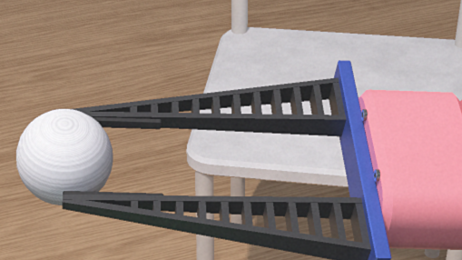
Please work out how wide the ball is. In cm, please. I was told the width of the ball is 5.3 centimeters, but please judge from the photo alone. About 3.8 centimeters.
